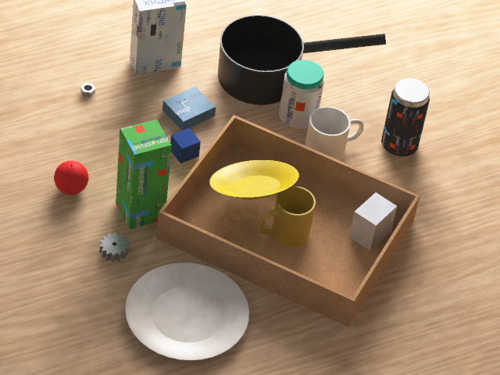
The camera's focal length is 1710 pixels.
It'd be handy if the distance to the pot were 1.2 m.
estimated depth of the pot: 3.57 m
